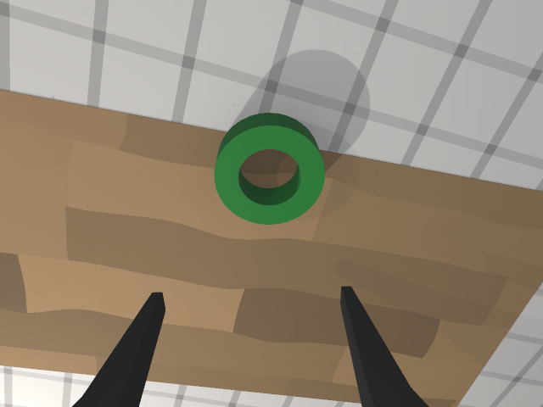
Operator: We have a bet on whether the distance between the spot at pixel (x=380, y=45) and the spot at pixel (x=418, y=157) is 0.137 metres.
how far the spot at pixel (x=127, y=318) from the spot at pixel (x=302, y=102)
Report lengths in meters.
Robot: 0.185 metres
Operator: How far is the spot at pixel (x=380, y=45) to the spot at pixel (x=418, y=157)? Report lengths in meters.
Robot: 0.066 metres
